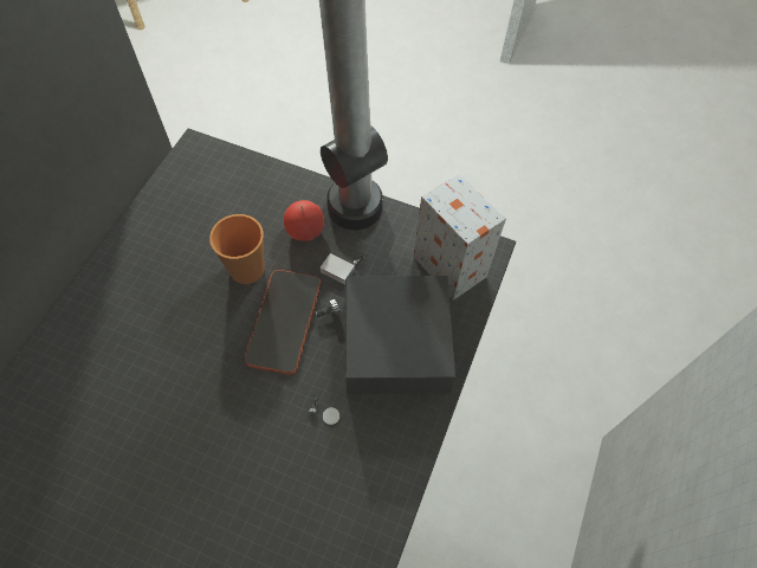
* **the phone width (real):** 0.077m.
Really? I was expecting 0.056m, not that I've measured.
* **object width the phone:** 0.077m.
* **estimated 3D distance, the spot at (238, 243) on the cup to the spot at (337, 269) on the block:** 0.154m.
